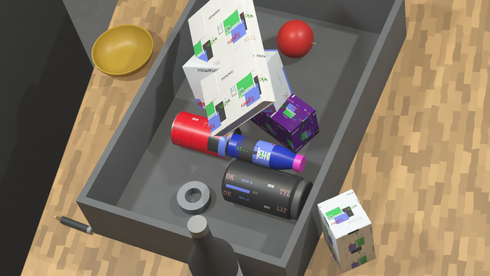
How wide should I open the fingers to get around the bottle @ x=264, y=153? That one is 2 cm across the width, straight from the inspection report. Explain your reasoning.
Physical span = 2.0 cm (as stated)
Answer: 2.0 cm
